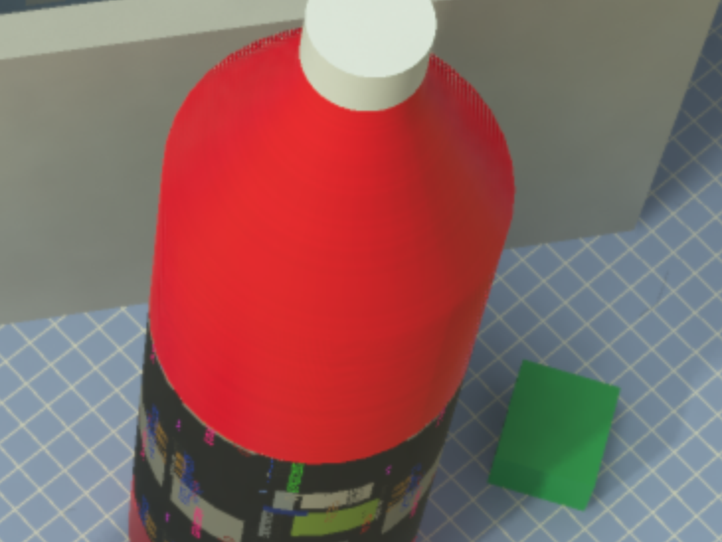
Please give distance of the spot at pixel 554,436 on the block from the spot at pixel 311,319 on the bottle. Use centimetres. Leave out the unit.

24.5

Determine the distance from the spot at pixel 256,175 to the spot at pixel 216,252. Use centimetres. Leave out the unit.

2.6

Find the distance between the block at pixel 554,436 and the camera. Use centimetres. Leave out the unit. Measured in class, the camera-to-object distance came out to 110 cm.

110

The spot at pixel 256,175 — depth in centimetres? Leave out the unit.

84.5

